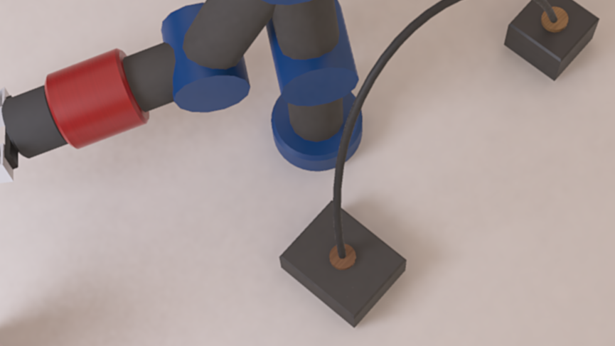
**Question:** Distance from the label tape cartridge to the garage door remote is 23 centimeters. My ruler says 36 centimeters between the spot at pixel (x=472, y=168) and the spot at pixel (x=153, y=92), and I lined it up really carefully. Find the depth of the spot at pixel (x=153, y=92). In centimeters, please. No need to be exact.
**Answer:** 117

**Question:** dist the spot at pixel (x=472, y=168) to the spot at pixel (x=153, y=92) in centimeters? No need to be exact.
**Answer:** 36

